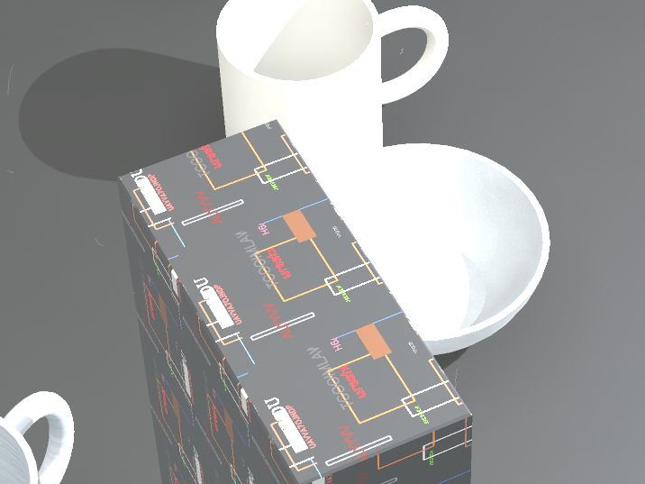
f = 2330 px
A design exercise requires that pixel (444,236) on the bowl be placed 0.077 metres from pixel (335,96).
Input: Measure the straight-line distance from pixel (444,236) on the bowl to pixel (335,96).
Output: 0.082 metres
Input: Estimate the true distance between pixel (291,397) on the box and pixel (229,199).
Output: 0.087 metres
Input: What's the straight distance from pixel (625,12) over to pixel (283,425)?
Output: 0.499 metres
